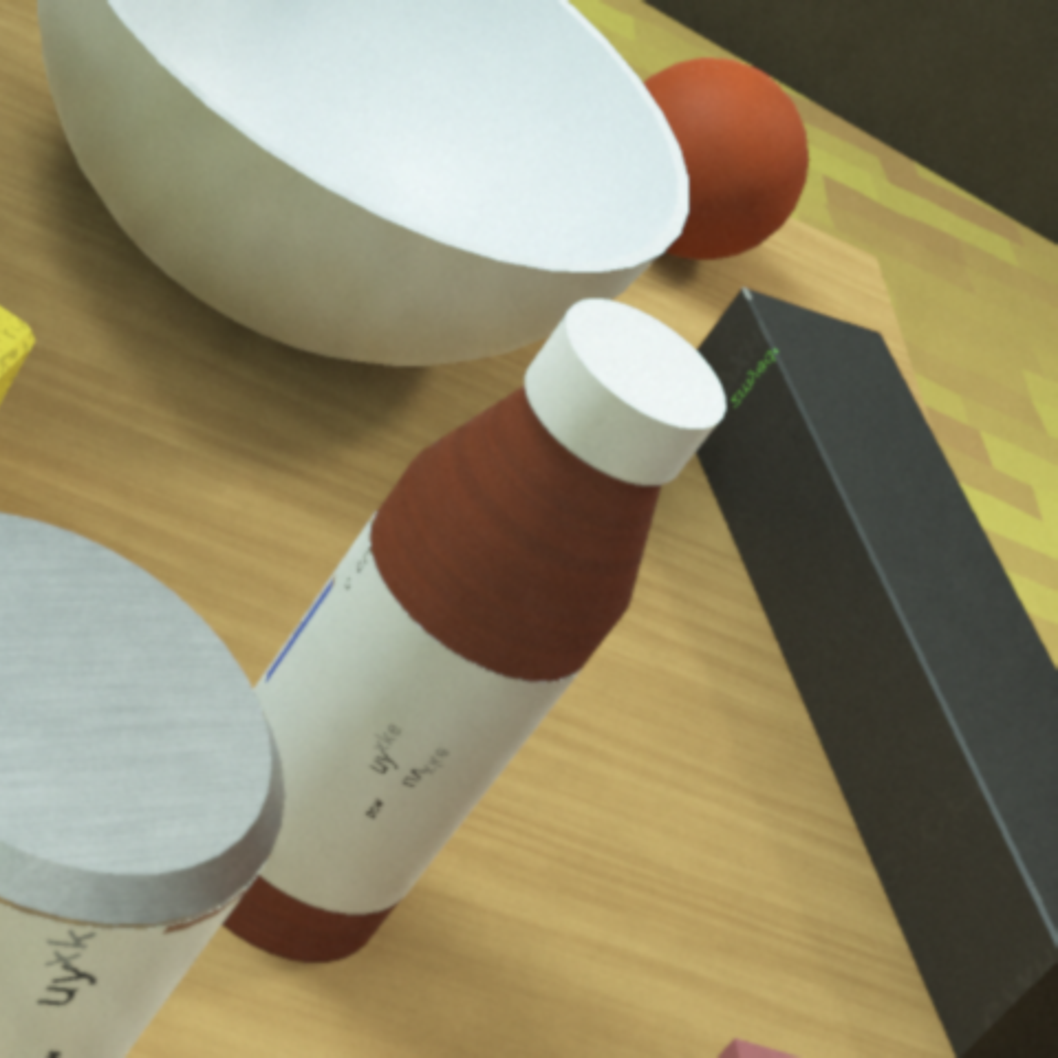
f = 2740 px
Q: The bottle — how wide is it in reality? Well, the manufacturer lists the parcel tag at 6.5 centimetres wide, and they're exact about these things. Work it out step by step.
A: Depth ≈ 46.6 cm
Edges: (347, 553), (552, 707)
Size in pixels = √((552 - 347)² + (707 - 553)²) = 256 px
Physical size = depth × size in pixels / focal length = 46.6 × 256 / 2740 = 4.4 cm
